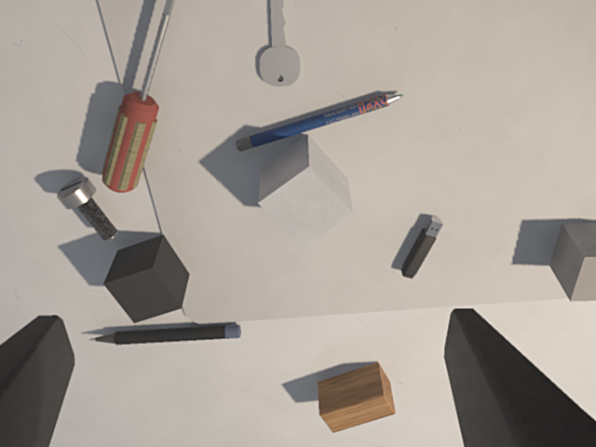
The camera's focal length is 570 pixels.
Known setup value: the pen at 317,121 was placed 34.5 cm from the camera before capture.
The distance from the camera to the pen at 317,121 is 34.5 cm.
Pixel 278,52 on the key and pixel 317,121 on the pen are 4.7 cm apart.
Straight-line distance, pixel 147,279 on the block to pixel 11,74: 14.8 cm.
